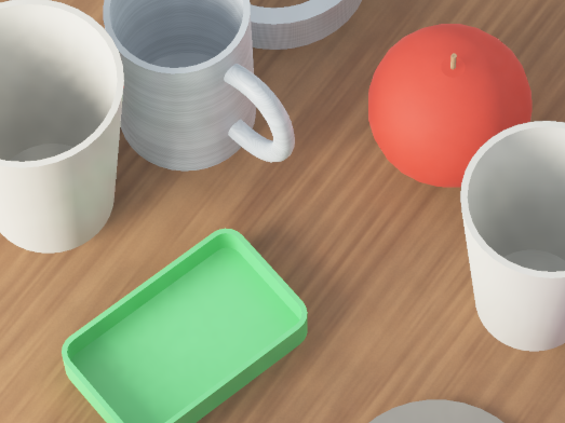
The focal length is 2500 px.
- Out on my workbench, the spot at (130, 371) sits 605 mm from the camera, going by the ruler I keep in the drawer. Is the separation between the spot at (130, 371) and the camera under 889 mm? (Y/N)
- Y
